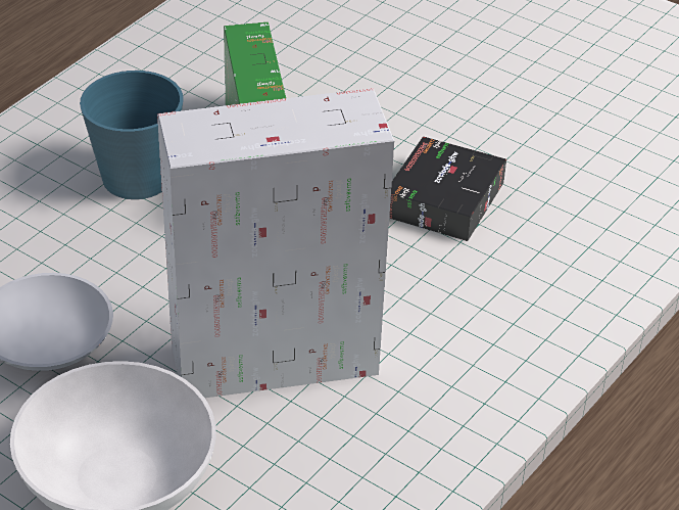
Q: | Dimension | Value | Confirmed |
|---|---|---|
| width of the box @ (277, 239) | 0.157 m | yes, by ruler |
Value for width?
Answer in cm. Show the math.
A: True size = 15.7 cm (your figure)
So the width is 15.7 cm.
